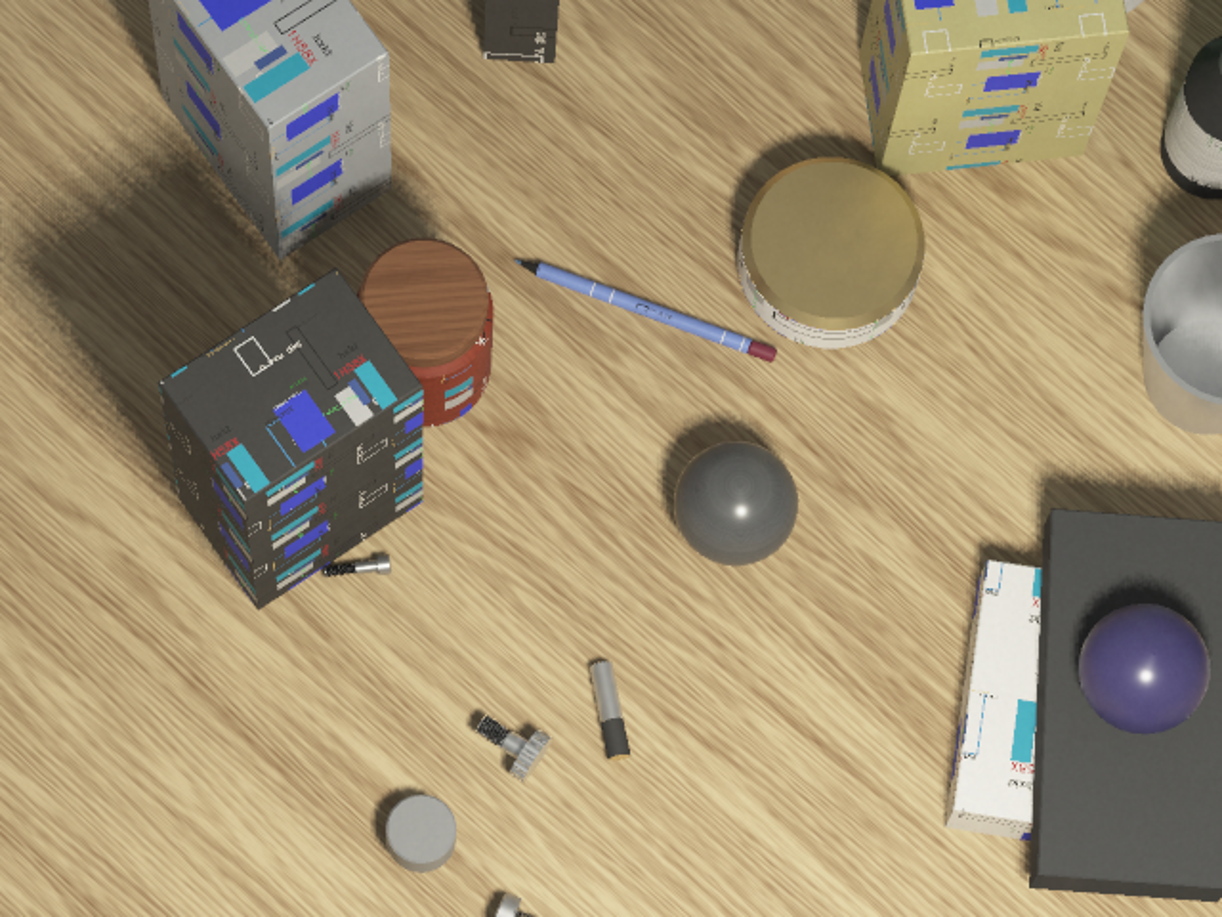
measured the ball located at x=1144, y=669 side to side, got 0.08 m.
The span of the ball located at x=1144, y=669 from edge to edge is 0.08 m.
